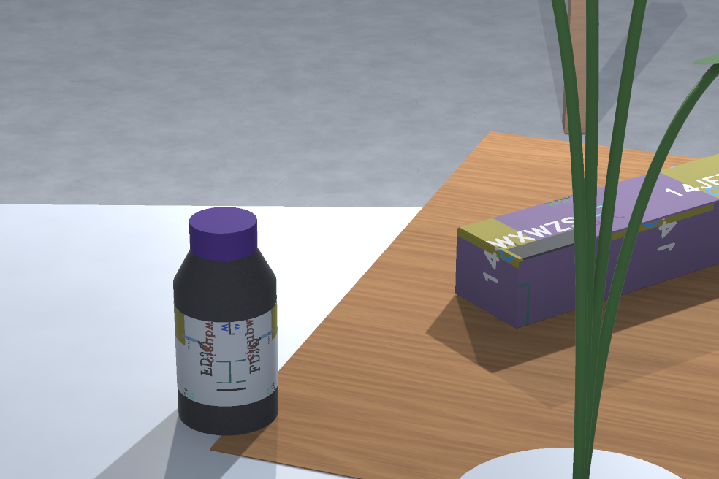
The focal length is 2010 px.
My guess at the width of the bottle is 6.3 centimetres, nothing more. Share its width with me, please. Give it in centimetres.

4.5

